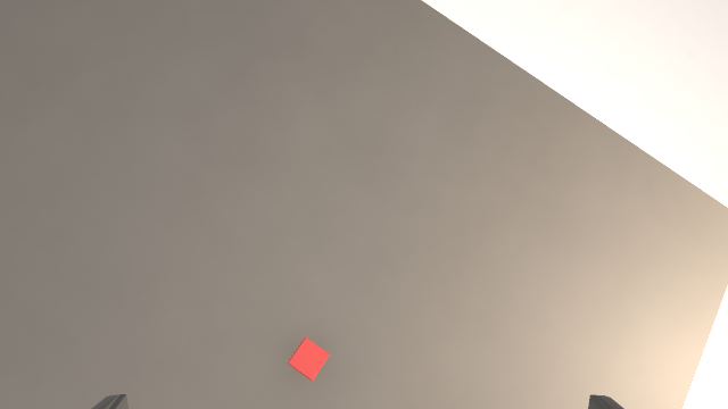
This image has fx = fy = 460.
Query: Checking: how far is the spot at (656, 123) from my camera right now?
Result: 147.6 cm
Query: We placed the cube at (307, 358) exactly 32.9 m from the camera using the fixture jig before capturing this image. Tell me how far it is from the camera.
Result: That 32.9 m doesn't fit this picture. I'd estimate 32.9 cm.
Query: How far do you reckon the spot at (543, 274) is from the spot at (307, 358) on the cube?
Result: 21.2 cm
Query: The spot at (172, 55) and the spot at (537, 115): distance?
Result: 33.8 cm
